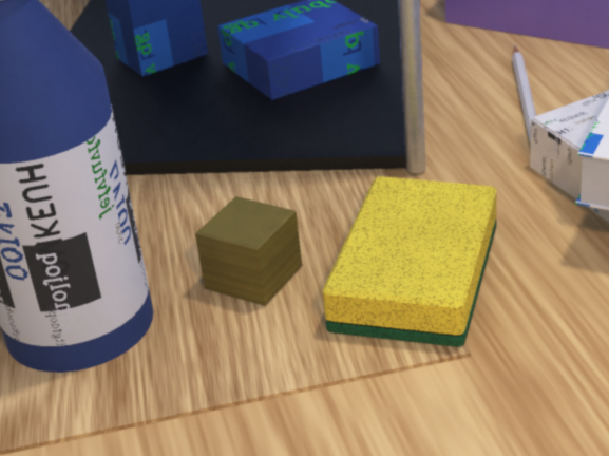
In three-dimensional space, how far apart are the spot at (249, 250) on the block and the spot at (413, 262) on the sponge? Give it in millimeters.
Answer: 75 mm
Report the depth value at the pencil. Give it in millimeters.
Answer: 691 mm
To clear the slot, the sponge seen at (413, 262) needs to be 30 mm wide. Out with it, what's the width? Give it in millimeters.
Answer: 68 mm
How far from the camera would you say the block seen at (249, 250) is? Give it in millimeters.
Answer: 506 mm
